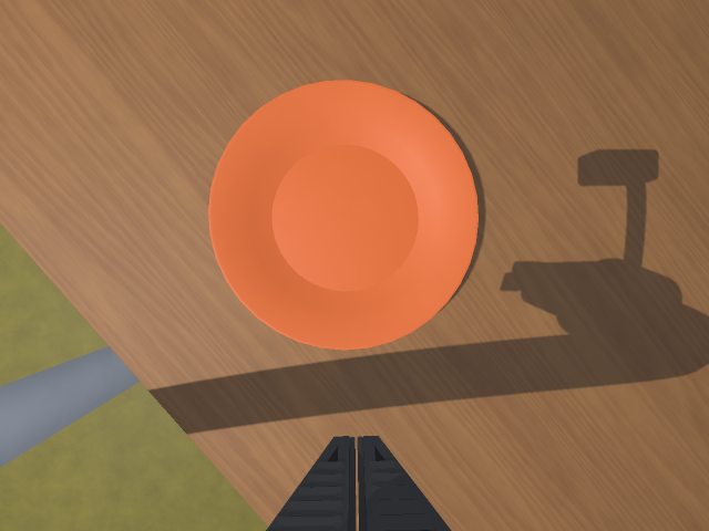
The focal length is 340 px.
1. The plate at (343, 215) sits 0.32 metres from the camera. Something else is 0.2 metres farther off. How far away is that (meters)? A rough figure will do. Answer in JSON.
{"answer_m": 0.52}
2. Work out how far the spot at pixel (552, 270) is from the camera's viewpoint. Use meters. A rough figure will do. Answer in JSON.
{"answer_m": 0.34}
